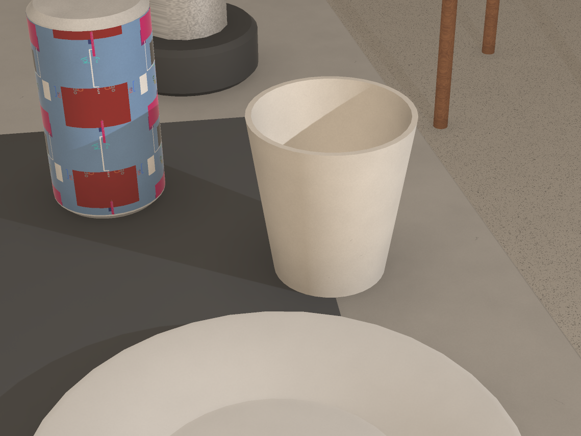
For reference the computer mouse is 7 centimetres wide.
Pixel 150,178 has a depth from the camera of 60.6 centimetres.
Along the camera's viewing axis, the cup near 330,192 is 49.7 centimetres out.
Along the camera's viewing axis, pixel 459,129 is 204 centimetres out.
